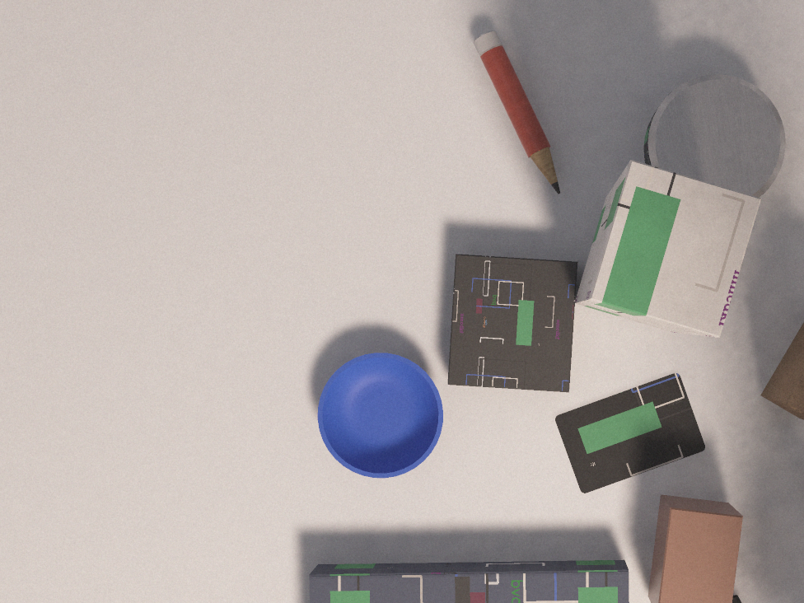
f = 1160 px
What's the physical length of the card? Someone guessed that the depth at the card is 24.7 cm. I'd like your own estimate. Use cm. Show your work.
Depth ≈ 75.1 cm
Edges: (567, 455), (692, 410)
Span in pixels = √((692 − 567)² + (455 − 410)²) = 133 px
Actual span = depth × span in pixels / focal length = 75.1 × 133 / 1160 = 8.6 cm
